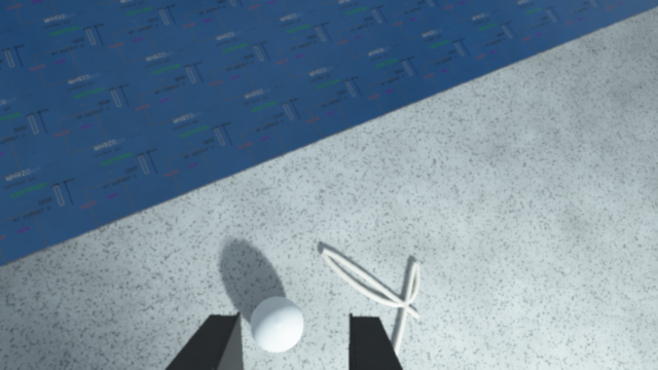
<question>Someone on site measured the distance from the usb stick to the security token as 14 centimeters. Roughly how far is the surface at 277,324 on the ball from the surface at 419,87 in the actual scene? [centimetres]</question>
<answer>132 cm</answer>
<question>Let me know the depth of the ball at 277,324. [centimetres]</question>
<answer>35.7 cm</answer>
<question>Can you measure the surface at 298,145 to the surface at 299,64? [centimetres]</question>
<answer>30.4 cm</answer>
